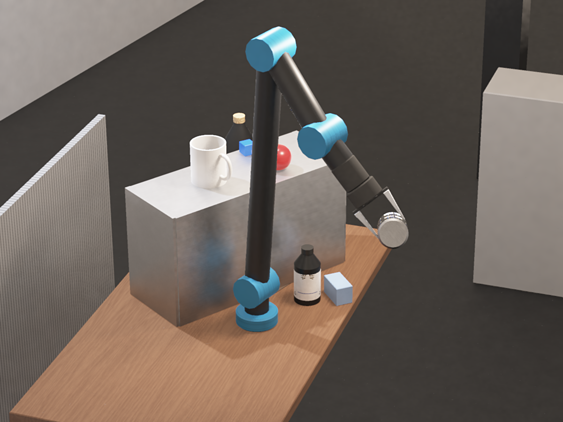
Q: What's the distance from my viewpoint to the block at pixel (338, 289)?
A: It's 4.24 m away.
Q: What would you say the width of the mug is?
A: That'd be about 0.1 m.
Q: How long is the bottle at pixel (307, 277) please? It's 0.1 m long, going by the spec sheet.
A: 0.1 m end to end.
